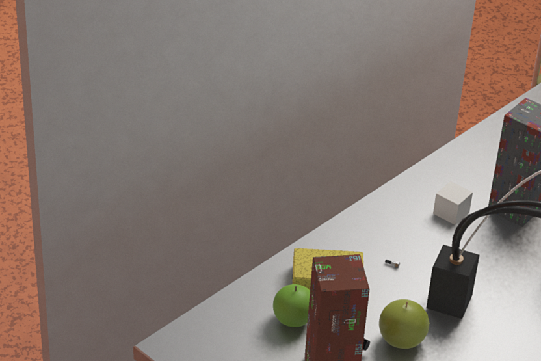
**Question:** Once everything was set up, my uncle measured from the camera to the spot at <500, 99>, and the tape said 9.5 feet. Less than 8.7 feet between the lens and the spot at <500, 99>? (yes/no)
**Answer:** No

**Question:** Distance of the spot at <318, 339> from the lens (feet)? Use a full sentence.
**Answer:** The spot at <318, 339> sits 4.9 feet from the camera.

